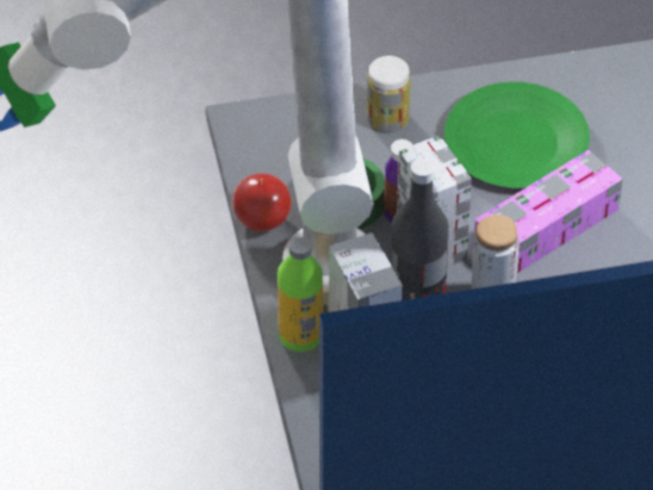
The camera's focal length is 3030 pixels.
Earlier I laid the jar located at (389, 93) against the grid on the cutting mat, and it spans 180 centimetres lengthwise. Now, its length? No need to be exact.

About 11 centimetres, going by the photo. Is 180 centimetres a typo?

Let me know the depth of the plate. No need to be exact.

441 centimetres

